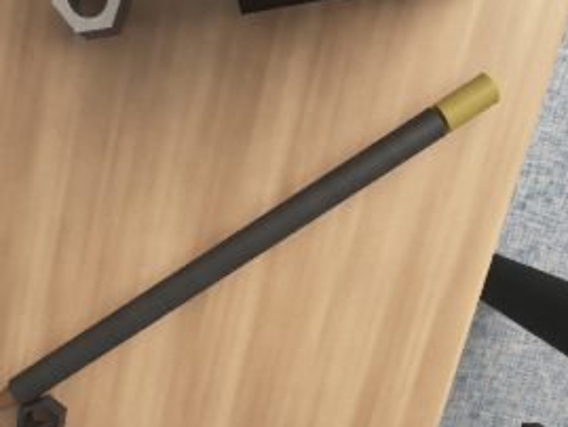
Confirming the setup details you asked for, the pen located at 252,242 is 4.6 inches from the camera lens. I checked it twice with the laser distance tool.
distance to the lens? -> 4.6 inches
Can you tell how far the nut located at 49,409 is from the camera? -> around 4.8 inches
